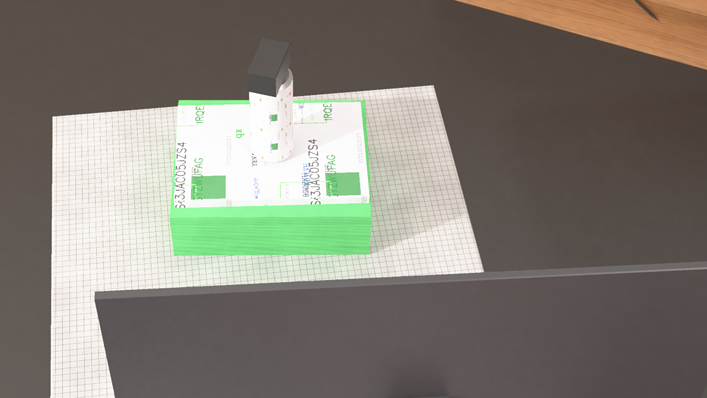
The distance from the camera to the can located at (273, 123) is 153 cm.
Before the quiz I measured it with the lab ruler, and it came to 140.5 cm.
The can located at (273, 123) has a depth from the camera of 140.5 cm.
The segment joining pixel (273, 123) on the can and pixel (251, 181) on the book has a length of 7.9 cm.
